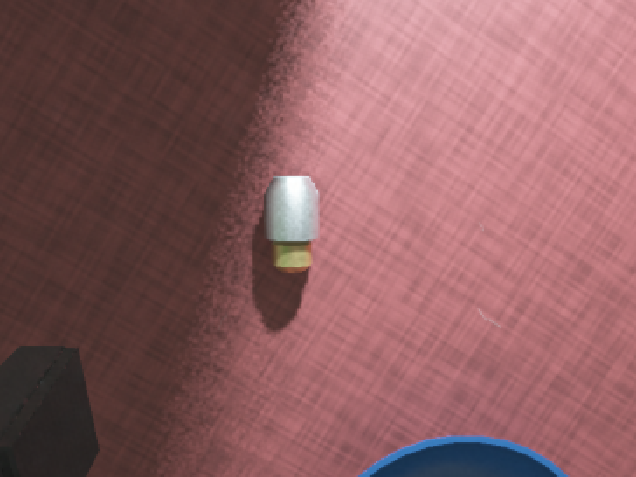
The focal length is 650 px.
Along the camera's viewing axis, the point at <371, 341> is 0.3m out.
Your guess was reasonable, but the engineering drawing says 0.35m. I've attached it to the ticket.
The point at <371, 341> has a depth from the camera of 0.35m.
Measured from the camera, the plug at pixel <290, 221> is 0.31m away.
